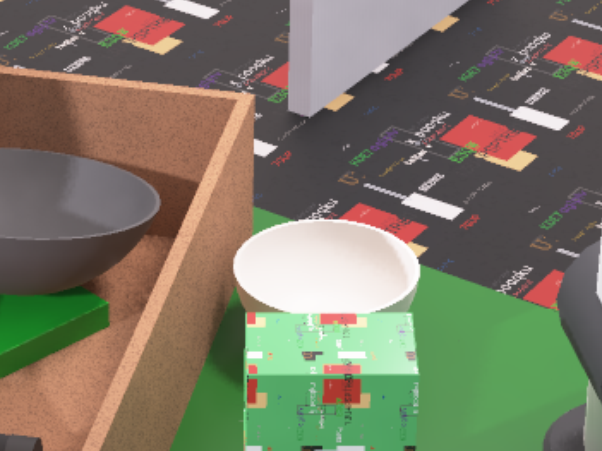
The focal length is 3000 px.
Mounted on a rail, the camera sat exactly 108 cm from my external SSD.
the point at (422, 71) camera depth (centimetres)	404
